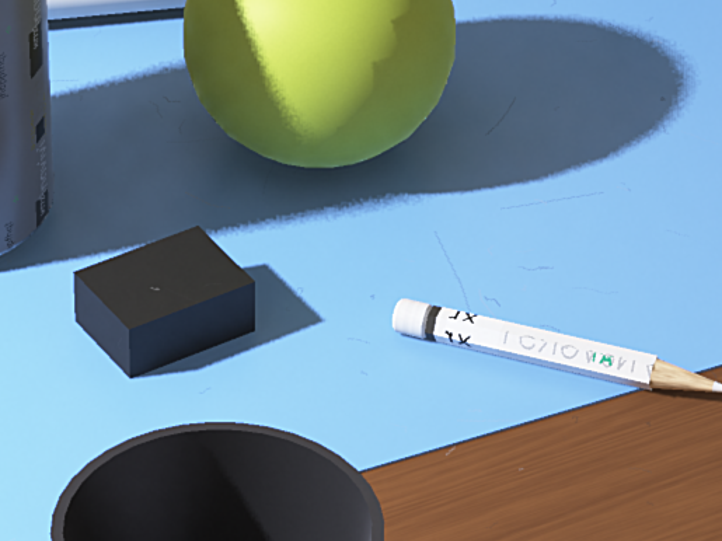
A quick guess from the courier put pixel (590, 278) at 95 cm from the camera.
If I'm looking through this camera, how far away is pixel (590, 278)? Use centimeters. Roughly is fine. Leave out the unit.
131
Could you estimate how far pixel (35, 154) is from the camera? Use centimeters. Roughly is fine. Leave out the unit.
130
